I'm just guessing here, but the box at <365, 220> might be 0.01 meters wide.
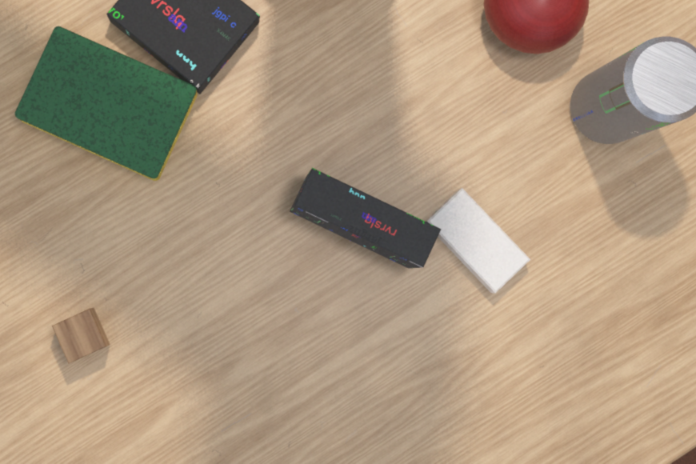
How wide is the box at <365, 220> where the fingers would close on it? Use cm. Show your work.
Distance from the camera ≈ 83.2 cm
Edge pixels: (354, 242), (375, 198)
Apparent size = √((375 - 354)² + (242 - 198)²) = 49 px
Focal length ≈ 1290 px
Real size = distance from the camera · apparent size / focal length = 83.2 · 49 / 1290 = 3.2 cm
